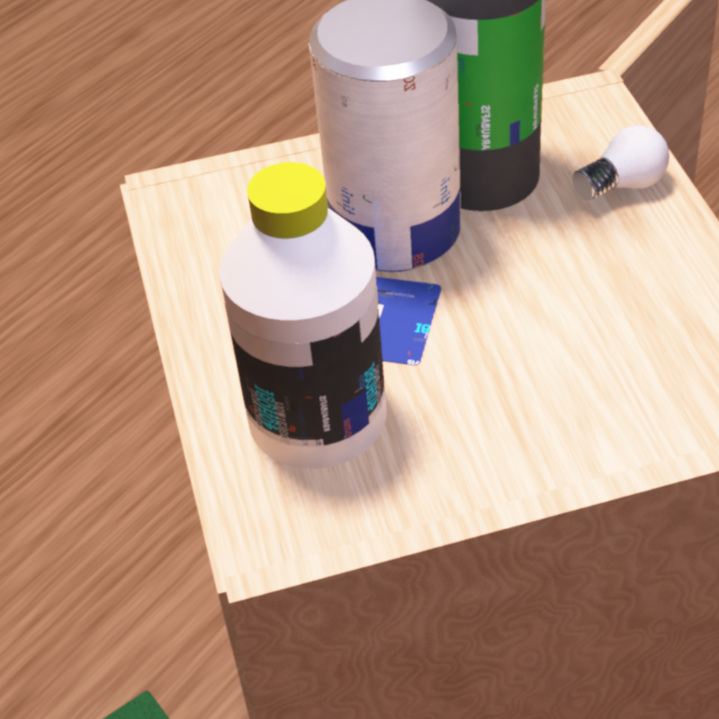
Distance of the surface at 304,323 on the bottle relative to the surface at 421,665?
approx 18.8 centimetres
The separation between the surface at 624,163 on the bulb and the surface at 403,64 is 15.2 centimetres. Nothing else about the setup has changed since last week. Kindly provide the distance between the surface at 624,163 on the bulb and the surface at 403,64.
According to the information above, 15.2 centimetres.
